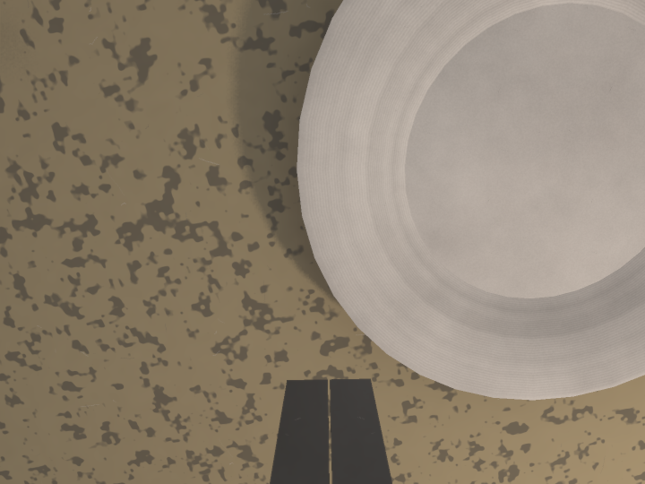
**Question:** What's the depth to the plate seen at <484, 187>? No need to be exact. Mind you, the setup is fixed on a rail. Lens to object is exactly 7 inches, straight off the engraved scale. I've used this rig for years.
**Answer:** 7 inches

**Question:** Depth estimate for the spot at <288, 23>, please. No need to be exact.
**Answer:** about 6 inches

